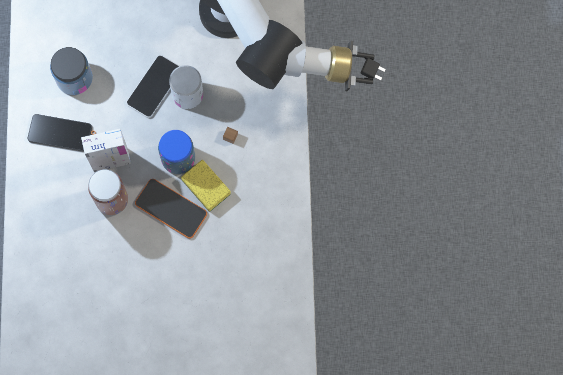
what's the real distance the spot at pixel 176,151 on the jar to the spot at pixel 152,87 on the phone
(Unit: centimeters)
22 centimetres
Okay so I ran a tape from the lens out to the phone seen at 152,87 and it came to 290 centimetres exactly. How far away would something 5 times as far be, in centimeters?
1450 centimetres
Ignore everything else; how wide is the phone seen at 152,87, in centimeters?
7 centimetres
